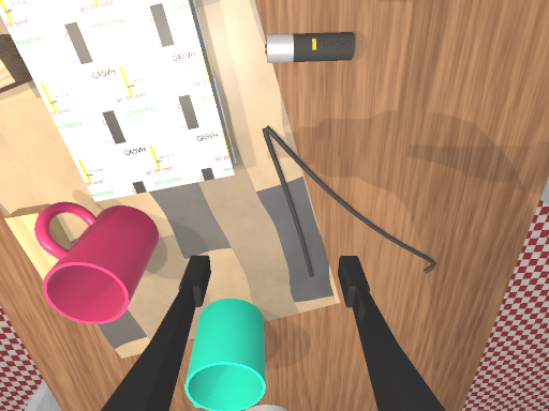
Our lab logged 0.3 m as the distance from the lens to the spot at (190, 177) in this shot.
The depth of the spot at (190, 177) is 0.3 m.
